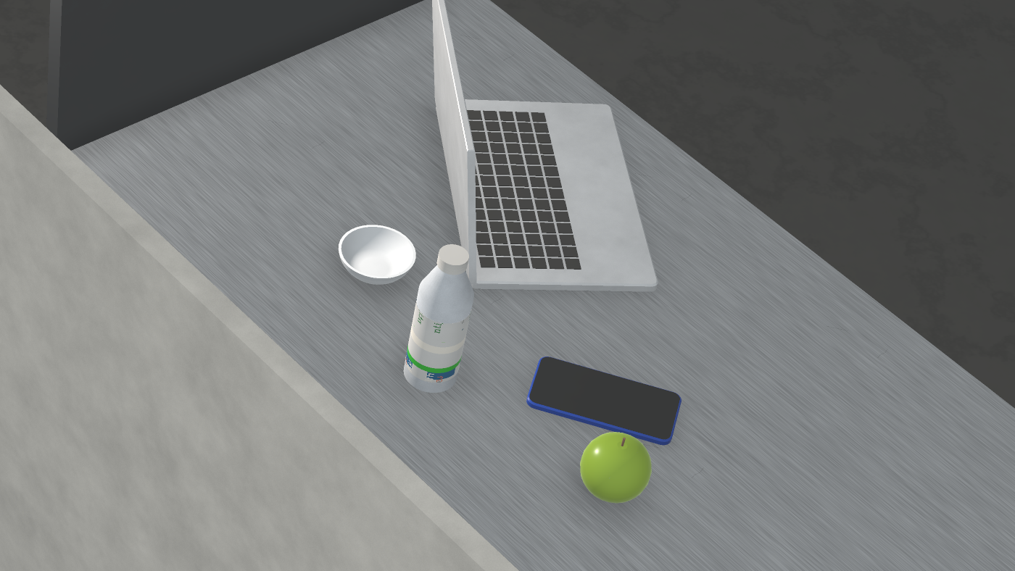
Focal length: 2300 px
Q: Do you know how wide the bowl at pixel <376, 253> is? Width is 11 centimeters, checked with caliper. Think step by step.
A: Physical size = 11.0 cm (from the question)
So the width is 11.0 cm.
